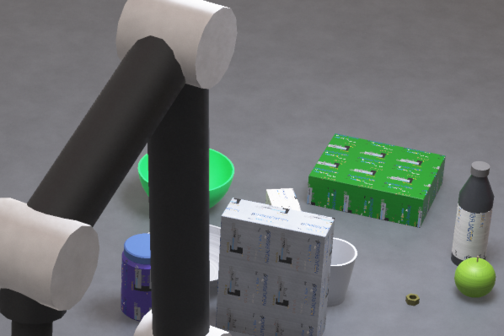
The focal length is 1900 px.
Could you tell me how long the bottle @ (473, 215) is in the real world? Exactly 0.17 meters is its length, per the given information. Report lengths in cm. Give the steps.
True size = 17.0 cm (from the question)
No estimate is needed, so the answer is 17.0 cm.
